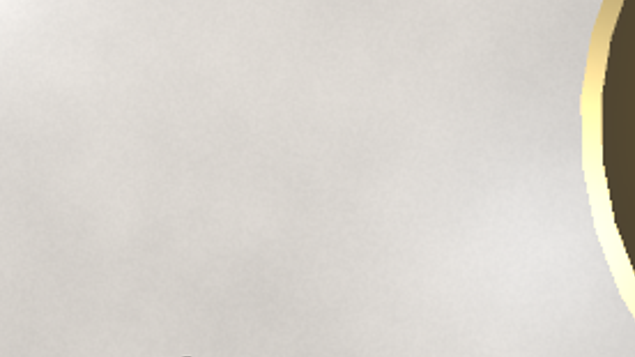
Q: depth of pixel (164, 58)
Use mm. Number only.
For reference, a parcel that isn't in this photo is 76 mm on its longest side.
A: 191
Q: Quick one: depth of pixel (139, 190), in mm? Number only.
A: 191
